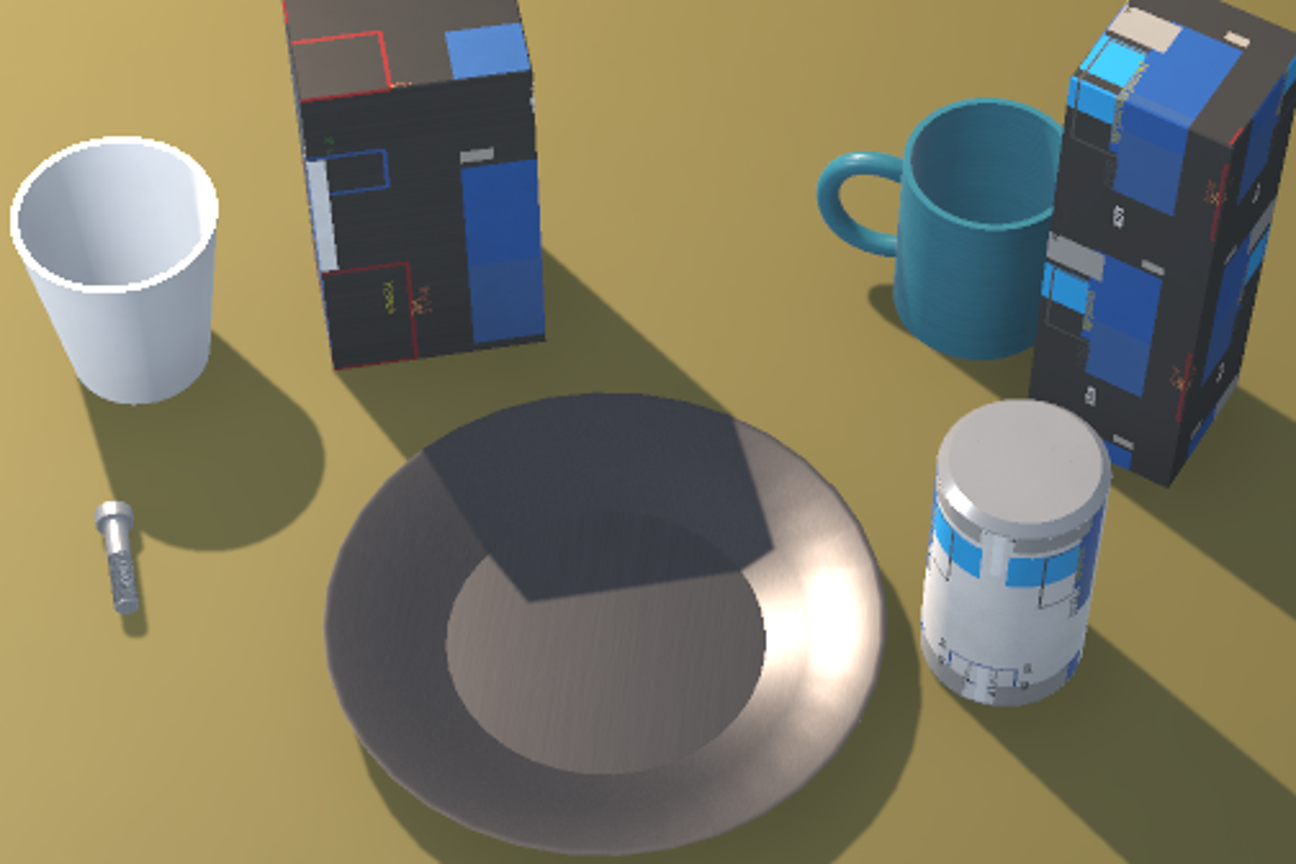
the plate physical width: 0.7 ft
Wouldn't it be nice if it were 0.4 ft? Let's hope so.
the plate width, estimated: 0.7 ft
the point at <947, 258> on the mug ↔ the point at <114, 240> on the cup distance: 1.2 ft
